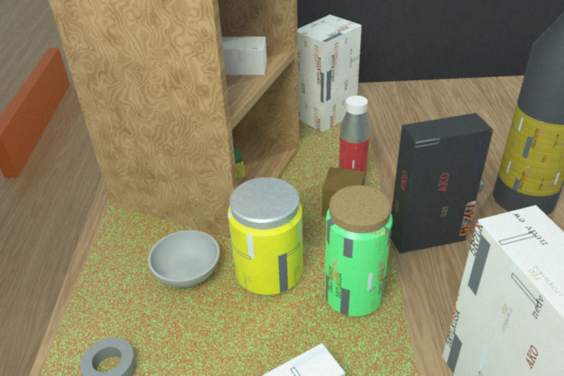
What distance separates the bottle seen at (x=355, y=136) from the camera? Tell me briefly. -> 78.4 cm, roughly.
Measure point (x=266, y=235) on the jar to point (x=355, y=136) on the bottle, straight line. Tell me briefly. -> My estimate is 24.3 cm.
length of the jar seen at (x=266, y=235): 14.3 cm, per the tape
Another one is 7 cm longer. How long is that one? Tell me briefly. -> That comes to 21.3 cm.
